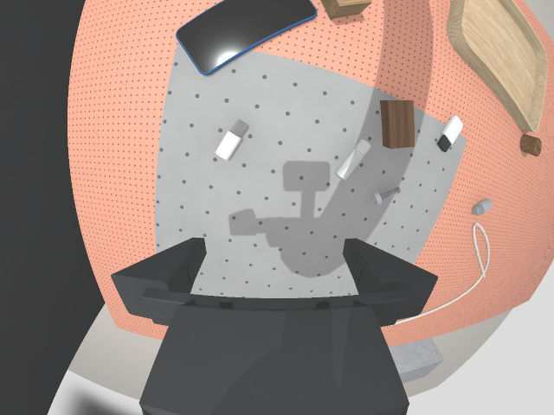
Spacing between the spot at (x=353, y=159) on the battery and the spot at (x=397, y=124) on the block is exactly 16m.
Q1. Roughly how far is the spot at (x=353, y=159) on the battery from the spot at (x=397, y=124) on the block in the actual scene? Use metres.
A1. It looks closer to 0.067m, so I'd double-check that 16m.

